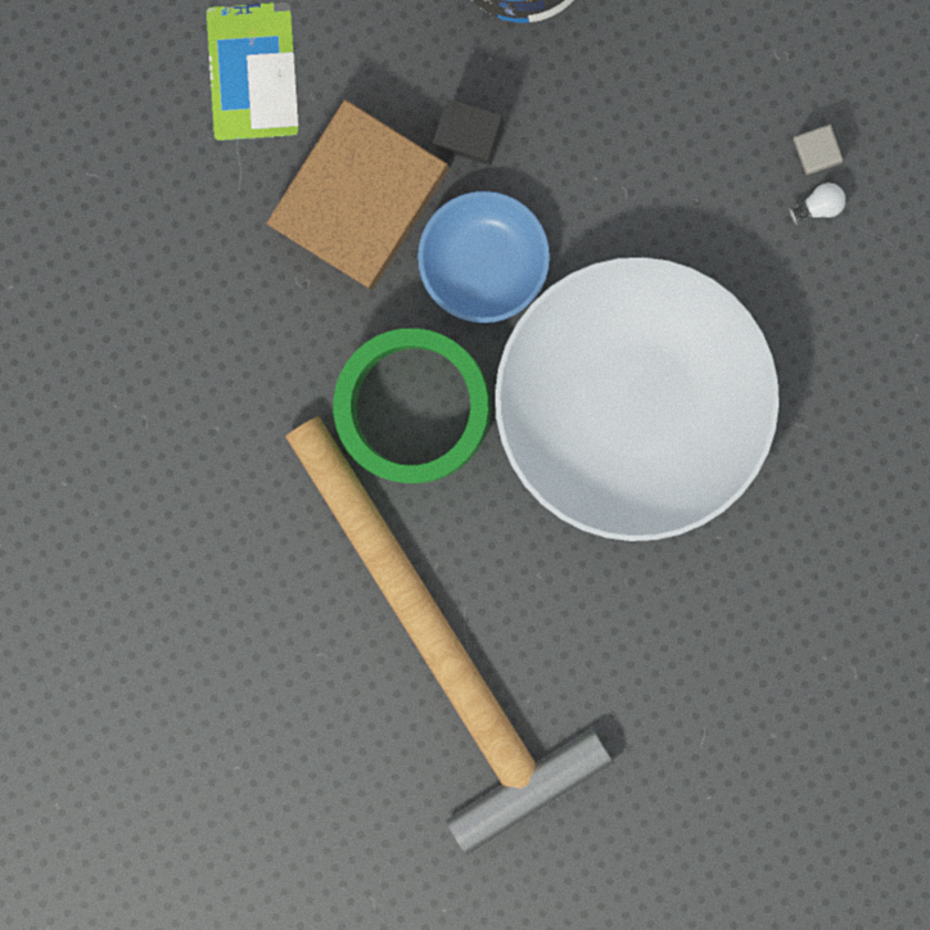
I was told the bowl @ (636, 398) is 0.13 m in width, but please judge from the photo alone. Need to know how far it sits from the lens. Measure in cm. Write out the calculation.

Actual size: about 17.8 cm
Edge pixels: (496, 399), (777, 399)
Size in pixels = 777 - 496 = 281 px
Focal length: about 4150 px
Distance from the camera = focal length * actual size / size in pixels = 4150 * 17.8 / 281 = 262.9 cm
